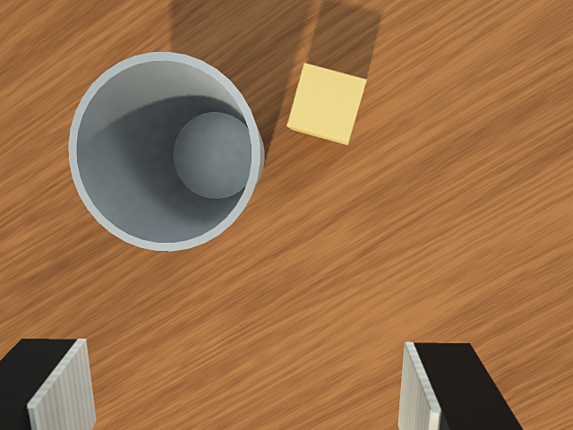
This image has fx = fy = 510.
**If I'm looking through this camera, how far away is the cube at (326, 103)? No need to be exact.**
22 centimeters

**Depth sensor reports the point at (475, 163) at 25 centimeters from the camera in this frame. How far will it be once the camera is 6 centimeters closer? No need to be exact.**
19 centimeters

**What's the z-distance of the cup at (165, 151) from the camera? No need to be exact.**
25 centimeters

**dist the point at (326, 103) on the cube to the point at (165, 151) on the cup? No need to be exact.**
8 centimeters

